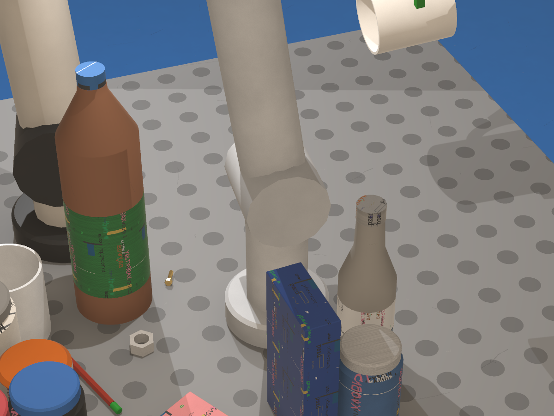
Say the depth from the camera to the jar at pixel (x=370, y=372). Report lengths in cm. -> 122.7
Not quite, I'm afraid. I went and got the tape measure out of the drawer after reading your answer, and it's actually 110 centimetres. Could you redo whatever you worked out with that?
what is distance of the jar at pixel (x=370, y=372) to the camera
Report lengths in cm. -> 110
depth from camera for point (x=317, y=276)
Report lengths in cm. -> 131.5
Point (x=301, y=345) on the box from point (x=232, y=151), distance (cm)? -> 23.1
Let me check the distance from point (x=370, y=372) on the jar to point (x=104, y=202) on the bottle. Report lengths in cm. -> 30.4
